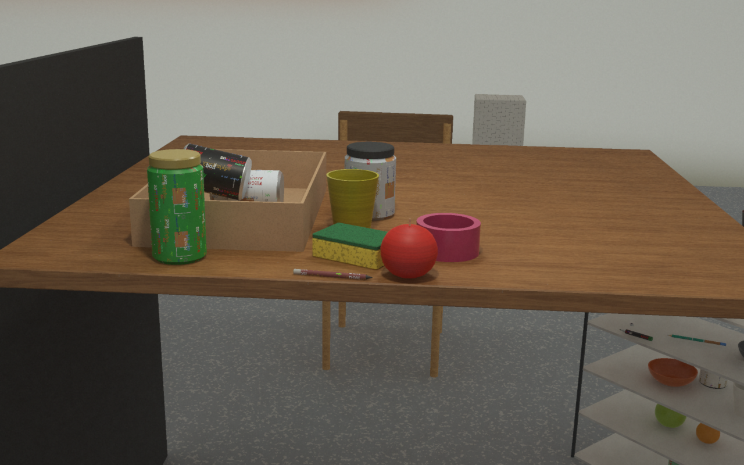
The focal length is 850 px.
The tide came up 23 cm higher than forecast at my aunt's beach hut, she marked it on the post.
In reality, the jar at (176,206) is 8 cm wide.
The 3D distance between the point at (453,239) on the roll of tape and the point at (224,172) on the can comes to 41 cm.
